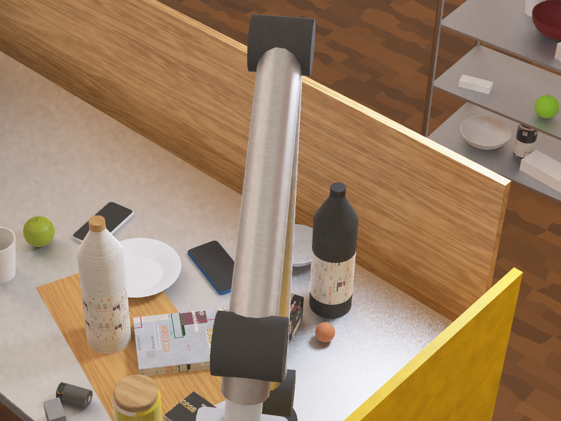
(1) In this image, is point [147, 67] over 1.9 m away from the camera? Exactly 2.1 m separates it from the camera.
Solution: Yes.
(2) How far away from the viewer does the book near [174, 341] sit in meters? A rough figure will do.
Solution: The camera is 1.7 m from the book near [174, 341].
